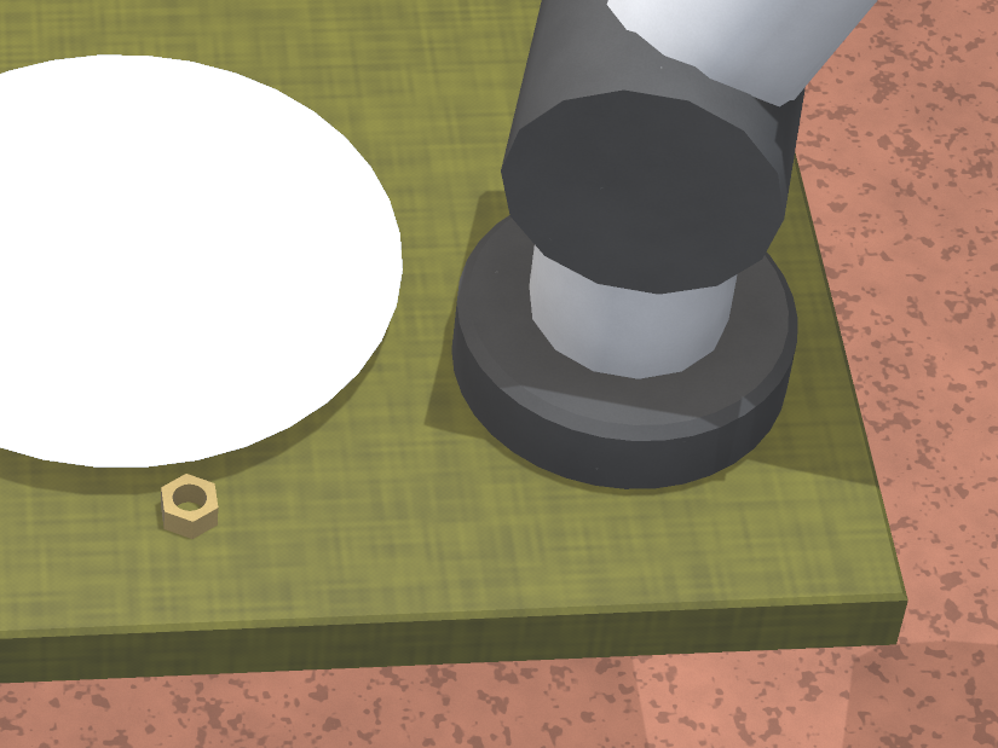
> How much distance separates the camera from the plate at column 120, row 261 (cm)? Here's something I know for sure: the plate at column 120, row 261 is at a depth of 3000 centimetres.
About 138 centimetres, going by the photo. Is 3000 centimetres a typo?
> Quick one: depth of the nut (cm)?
130 centimetres
